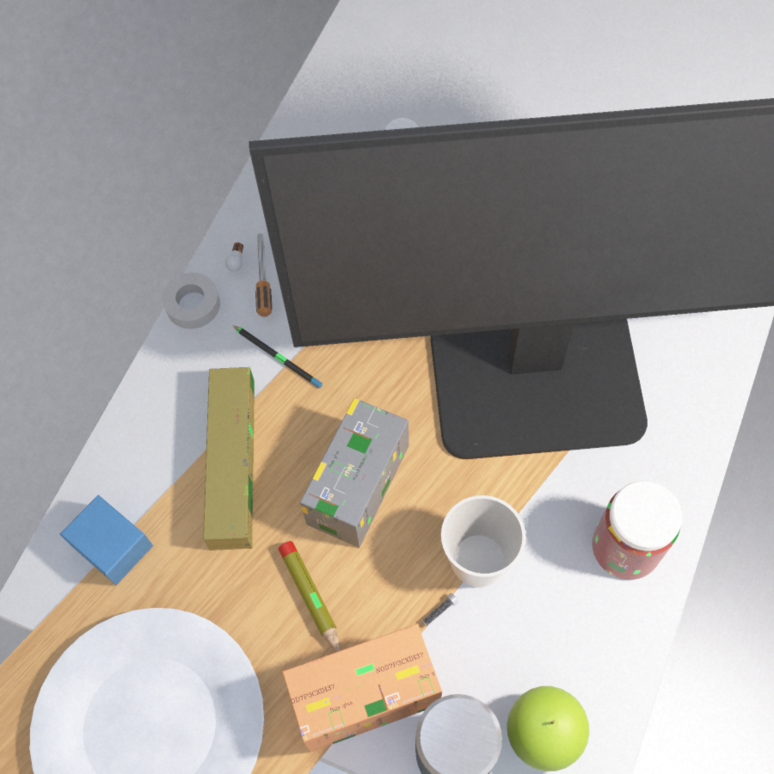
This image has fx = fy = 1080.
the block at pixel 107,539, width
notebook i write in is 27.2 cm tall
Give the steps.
Depth ≈ 108.4 cm
Endpoints: (78, 514), (135, 564)
Size in pixels = √((135 - 78)² + (564 - 514)²) = 76 px
Physical size = depth · size in pixels / focal length = 108.4 · 76 / 1080 = 7.6 cm
